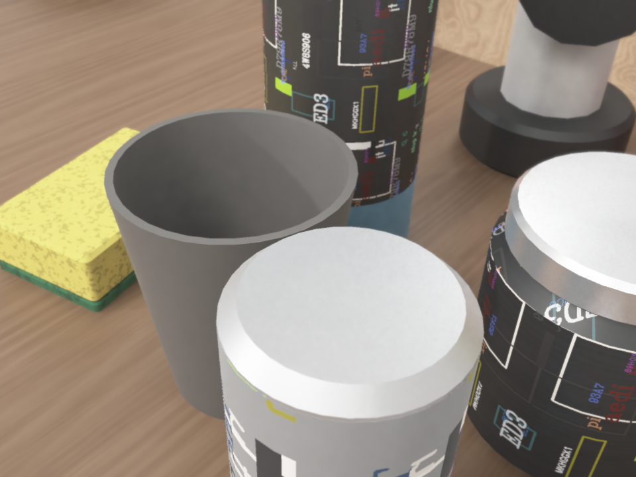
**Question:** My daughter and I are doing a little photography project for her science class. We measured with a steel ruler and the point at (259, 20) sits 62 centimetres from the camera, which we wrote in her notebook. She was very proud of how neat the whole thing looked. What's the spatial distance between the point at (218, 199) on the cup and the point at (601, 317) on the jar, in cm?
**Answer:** 15.4 centimetres

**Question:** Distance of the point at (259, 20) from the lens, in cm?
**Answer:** 62 centimetres

